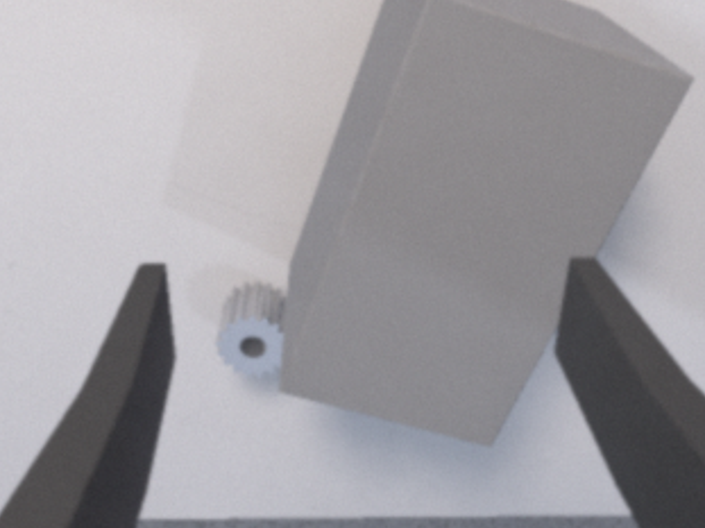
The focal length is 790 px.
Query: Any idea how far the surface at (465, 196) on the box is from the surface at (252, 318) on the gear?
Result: Roughly 104 mm
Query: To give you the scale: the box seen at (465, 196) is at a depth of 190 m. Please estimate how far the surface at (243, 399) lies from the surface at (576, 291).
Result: Roughly 217 mm
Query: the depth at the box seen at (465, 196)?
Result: That 190 m doesn't fit this picture. I'd estimate 193 mm.
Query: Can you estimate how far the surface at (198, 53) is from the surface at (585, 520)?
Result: Roughly 256 mm
